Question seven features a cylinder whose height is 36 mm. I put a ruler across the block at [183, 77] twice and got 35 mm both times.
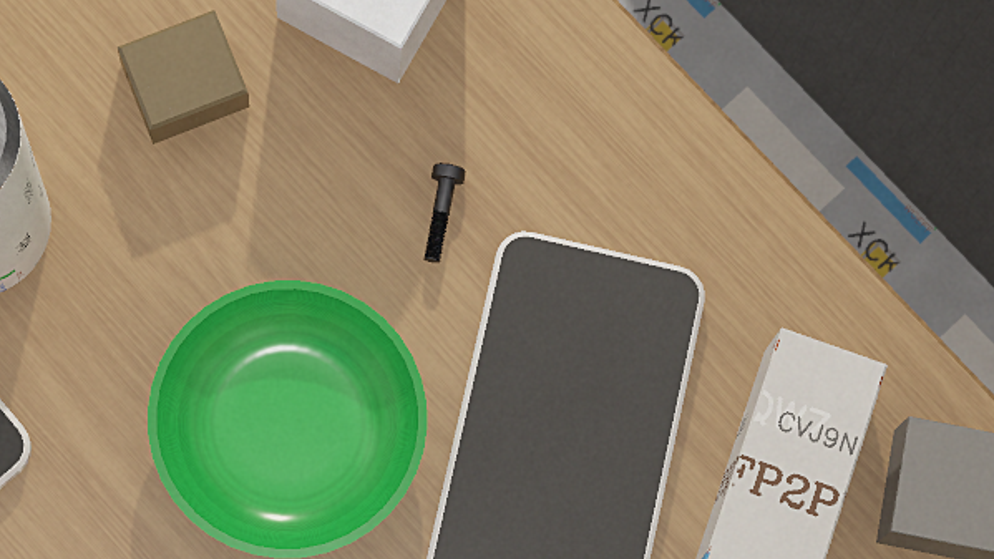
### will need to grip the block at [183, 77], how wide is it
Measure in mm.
35

